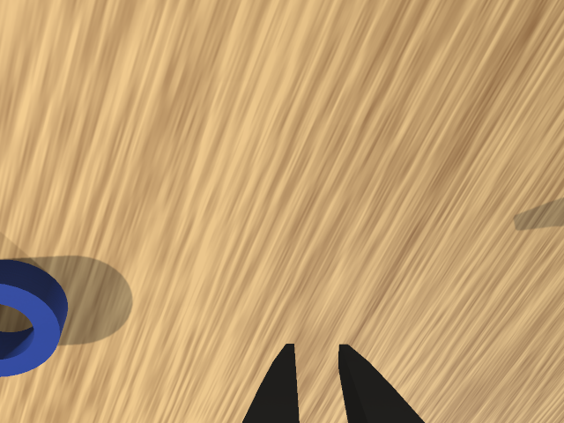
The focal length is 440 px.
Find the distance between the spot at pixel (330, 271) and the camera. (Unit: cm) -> 25 cm
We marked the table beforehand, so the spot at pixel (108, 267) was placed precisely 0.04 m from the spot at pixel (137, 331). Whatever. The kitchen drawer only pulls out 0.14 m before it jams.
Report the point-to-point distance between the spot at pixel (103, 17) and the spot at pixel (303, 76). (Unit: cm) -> 7.8 cm
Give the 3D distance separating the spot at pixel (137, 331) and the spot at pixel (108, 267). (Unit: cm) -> 4 cm
